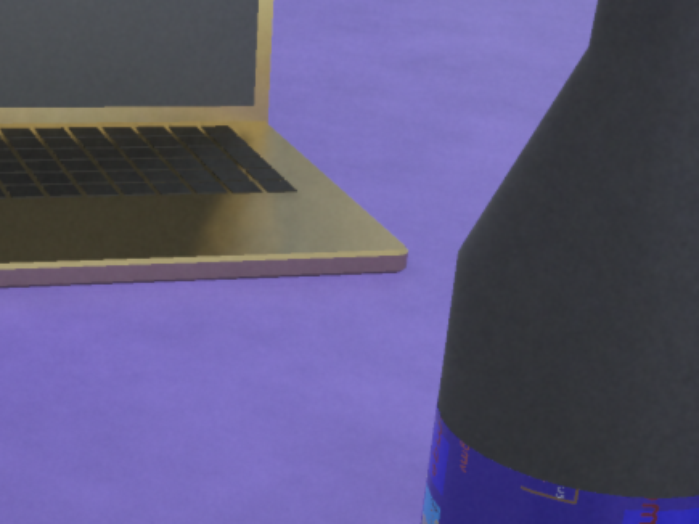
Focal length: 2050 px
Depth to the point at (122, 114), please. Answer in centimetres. ~113.2 cm.
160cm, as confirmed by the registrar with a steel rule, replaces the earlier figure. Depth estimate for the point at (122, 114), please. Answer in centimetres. 160 cm.
